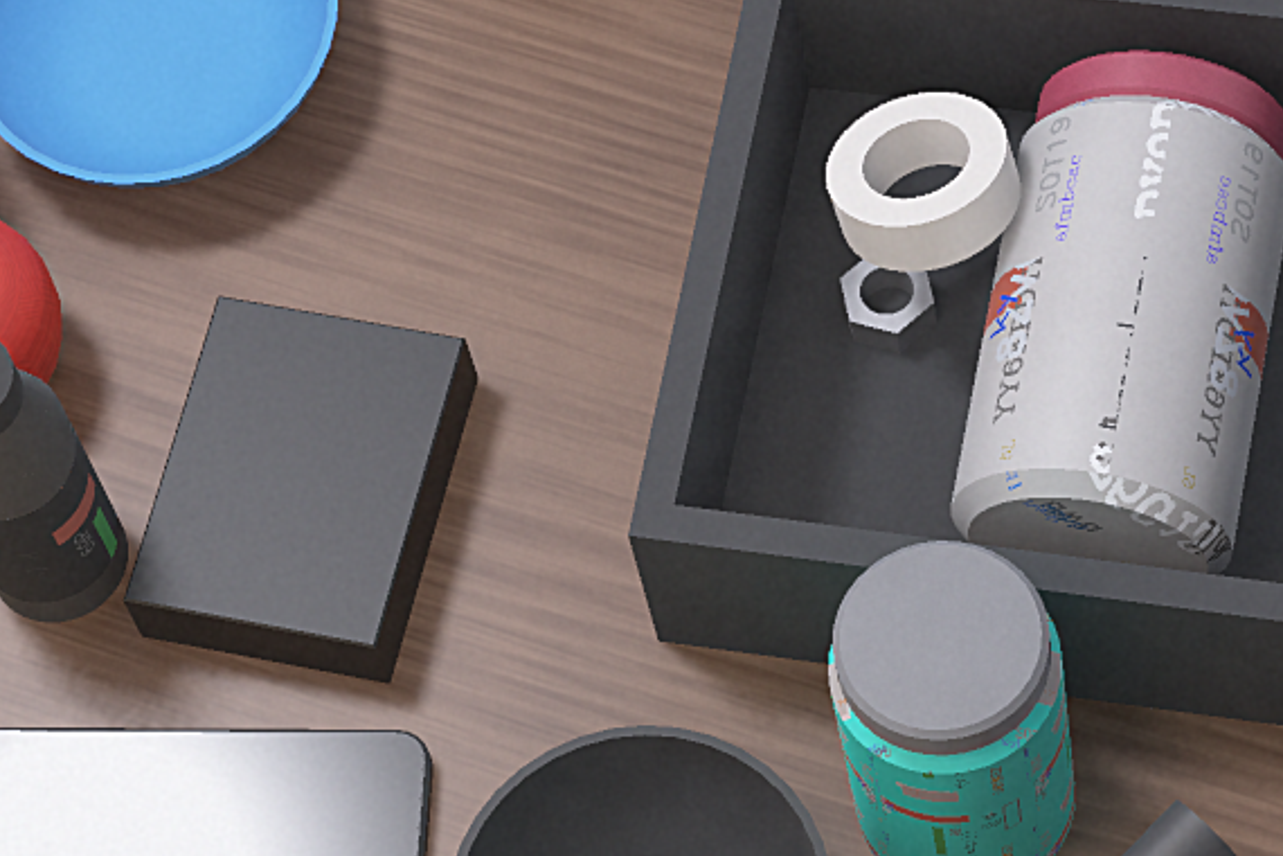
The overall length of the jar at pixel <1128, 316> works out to 0.15 meters.
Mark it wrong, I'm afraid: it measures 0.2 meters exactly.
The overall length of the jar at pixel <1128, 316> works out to 0.2 meters.
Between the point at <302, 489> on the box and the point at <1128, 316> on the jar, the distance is 0.34 meters.
